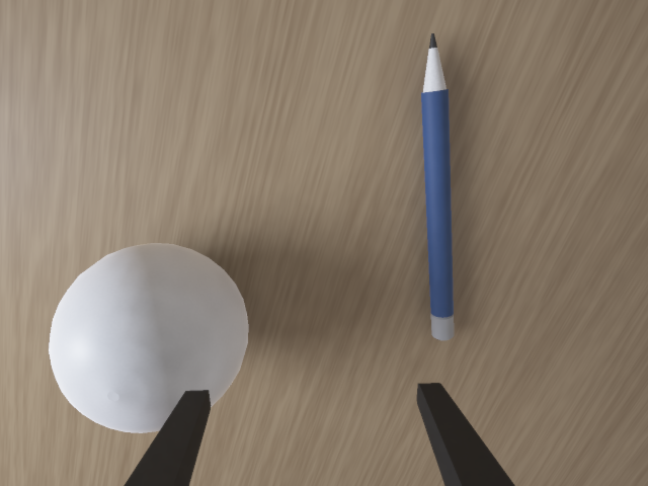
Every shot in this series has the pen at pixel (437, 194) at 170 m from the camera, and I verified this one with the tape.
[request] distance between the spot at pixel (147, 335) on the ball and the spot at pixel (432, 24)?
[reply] Roughly 153 mm in a straight line.
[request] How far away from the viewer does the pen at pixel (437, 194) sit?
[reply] 170 m can't be right. It looks like about 169 mm.
